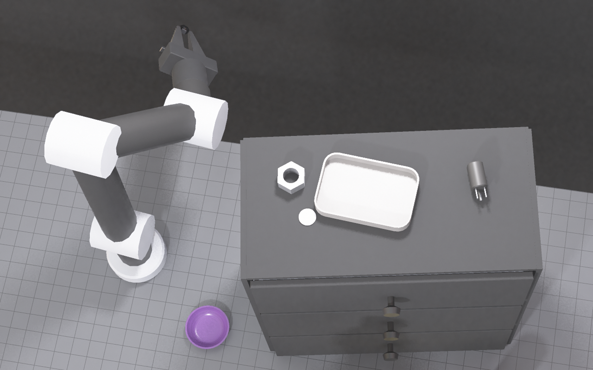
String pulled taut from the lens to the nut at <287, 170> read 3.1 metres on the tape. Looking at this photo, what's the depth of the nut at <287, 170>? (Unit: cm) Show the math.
Depth ≈ 310.0 cm (as stated)
There's nothing to calculate: the depth is 310.0 cm.
